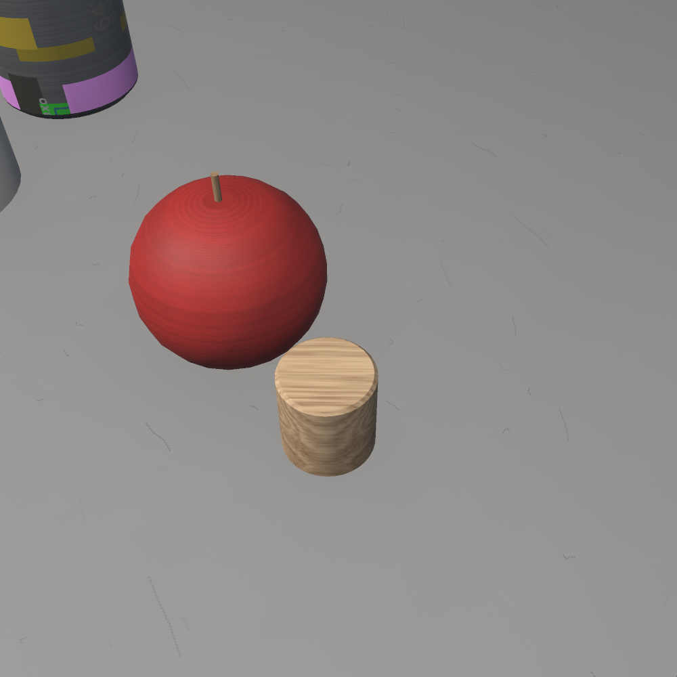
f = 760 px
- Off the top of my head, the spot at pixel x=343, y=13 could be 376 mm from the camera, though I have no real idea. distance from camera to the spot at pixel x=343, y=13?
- 493 mm
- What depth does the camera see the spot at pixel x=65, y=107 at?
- 400 mm
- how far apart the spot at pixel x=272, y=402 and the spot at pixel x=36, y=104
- 232 mm
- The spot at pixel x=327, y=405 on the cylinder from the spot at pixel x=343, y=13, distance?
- 349 mm
